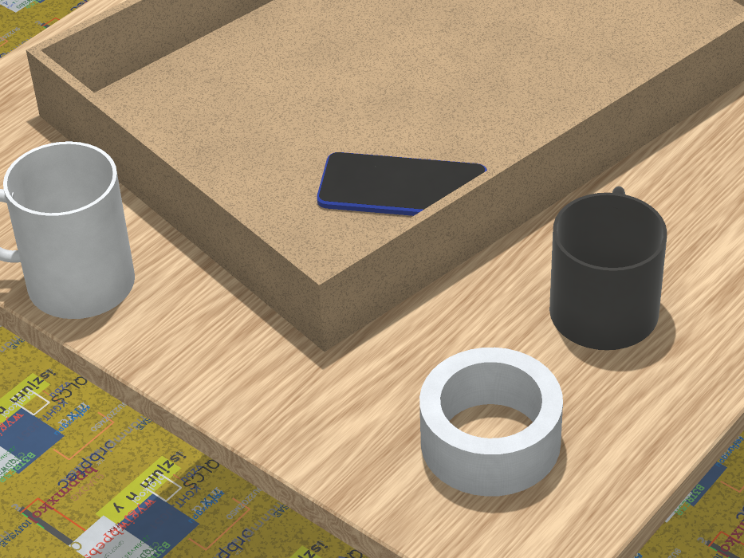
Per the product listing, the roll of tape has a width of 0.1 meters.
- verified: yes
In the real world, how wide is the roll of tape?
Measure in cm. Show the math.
True size = 10.0 cm, as given
No estimate is needed, so the answer is 10.0 cm.
